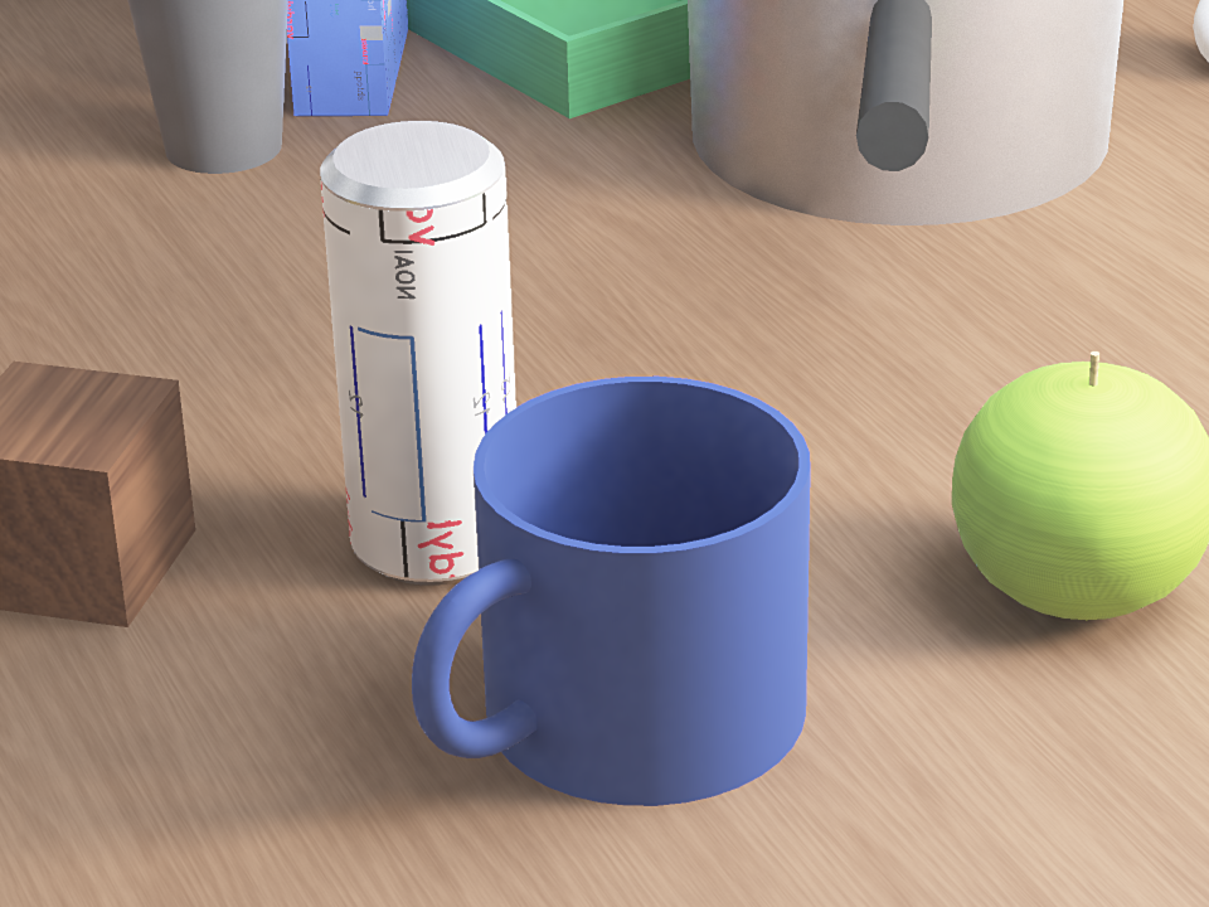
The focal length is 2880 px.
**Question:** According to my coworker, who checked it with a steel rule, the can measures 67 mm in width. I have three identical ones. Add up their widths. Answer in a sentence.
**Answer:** Going by the figure you gave, it's 201 mm.

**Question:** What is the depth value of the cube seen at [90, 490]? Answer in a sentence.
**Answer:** The camera depth at the cube seen at [90, 490] is 1084 mm.

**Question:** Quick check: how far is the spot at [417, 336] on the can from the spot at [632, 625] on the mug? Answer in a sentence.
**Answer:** A straight line from the spot at [417, 336] on the can to the spot at [632, 625] on the mug would be 161 mm long.

